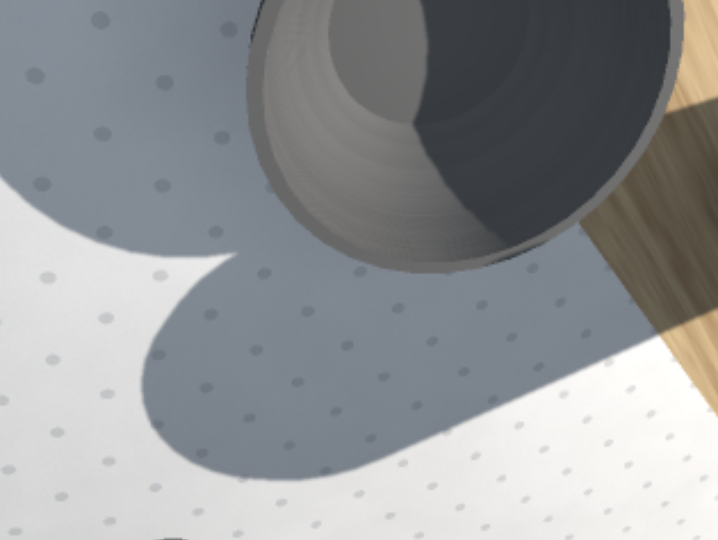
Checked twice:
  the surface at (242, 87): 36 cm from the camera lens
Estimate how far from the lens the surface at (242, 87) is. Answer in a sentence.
The camera is 36 cm from the surface at (242, 87).
